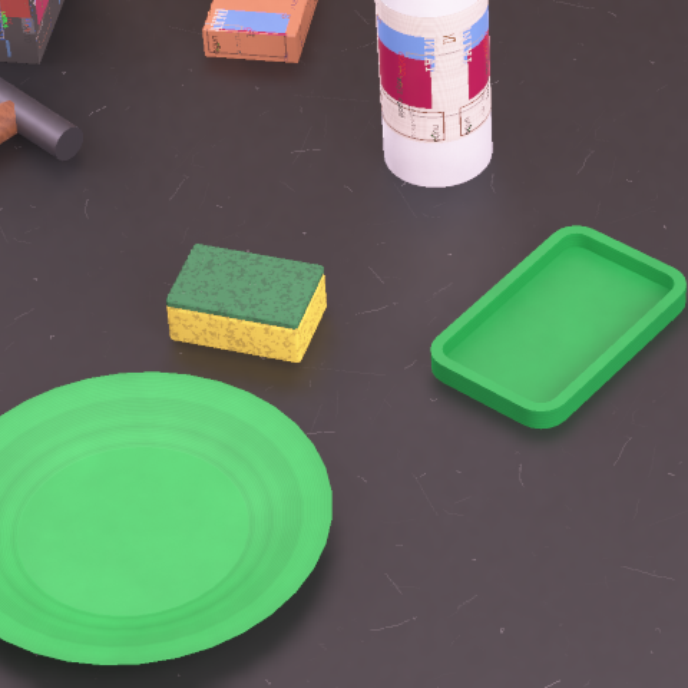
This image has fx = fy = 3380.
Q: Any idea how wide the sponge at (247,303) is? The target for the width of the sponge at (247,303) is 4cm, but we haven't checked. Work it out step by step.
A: Depth ≈ 226.1 cm
Edge pixels: (237, 350), (255, 254)
Size in the image = sqrt((255 - 237)^2 + (350 - 254)^2) = 98 px
Actual size = depth * size in the image / focal length = 226.1 * 98 / 3380 = 6.6 cm
